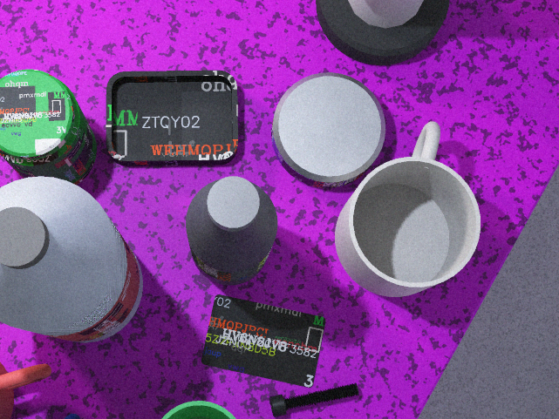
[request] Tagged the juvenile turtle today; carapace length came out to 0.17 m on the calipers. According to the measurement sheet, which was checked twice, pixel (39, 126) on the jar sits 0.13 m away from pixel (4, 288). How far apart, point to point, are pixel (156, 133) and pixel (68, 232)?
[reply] 0.218 m
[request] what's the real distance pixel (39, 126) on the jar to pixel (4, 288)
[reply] 0.13 m
